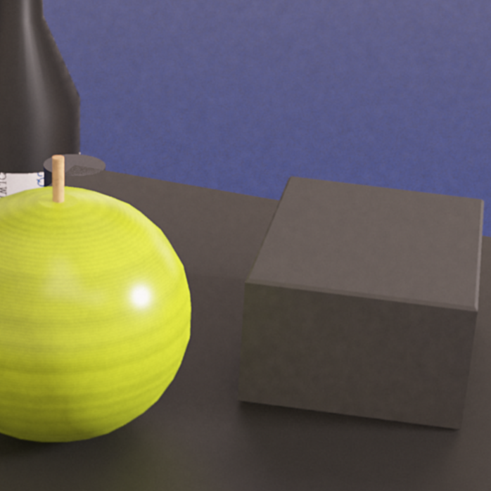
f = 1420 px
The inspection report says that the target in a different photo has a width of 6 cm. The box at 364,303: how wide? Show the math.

Distance from the camera: about 33.3 cm
Endpoints: (245, 286), (476, 315)
Size in the image = sqrt((476 - 245)^2 + (315 - 286)^2) = 233 px
Actual size = distance from the camera * size in the image / focal length = 33.3 * 233 / 1420 = 5.5 cm
